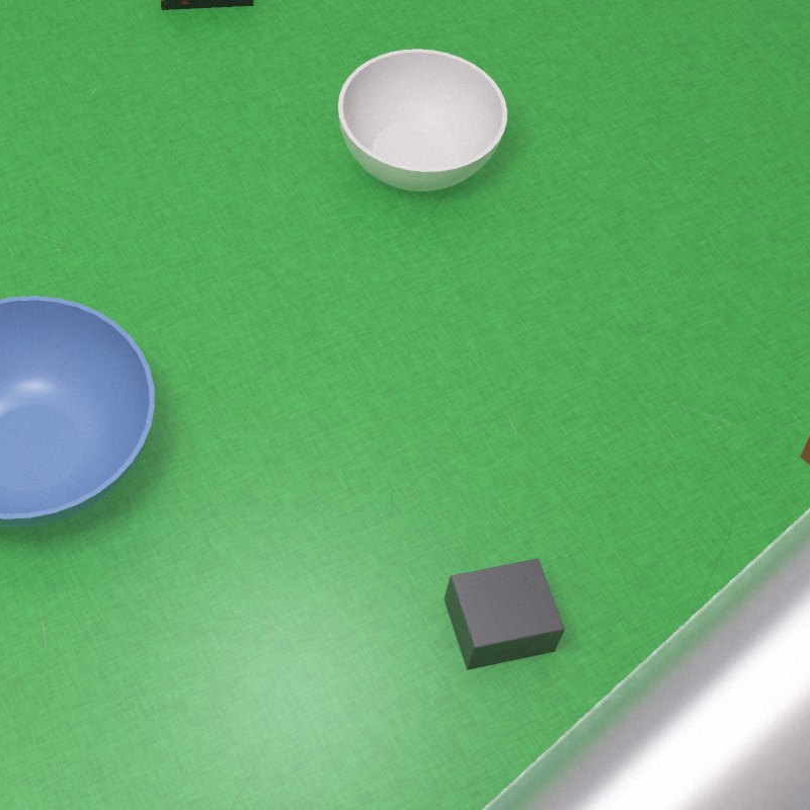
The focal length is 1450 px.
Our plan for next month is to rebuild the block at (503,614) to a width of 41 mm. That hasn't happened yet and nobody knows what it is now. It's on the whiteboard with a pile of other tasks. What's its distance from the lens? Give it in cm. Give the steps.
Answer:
Actual span ≈ 5.6 cm
Opposite edges: (452, 624), (554, 602)
Apparent span = sqrt((554 - 452)^2 + (624 - 602)^2) = 104 px
Depth = focal length * actual span / apparent span = 1450 * 5.6 / 104 = 78.1 cm
